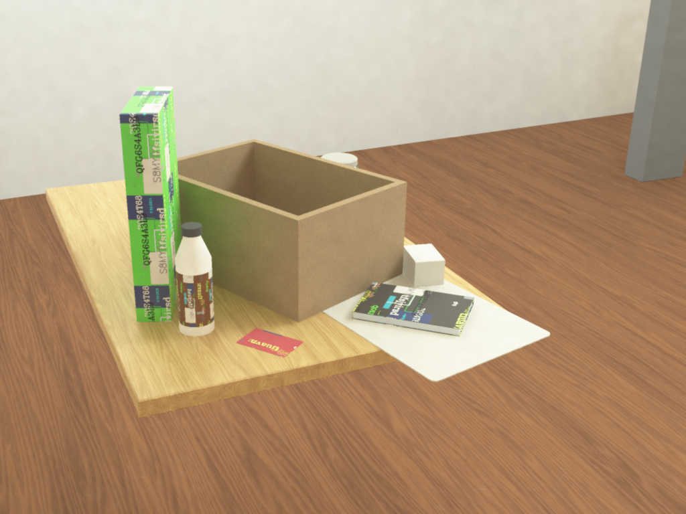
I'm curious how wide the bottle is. 0.05 meters.
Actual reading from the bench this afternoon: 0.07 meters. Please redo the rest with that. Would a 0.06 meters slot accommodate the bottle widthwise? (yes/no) No.
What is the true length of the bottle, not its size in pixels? 0.24 meters.
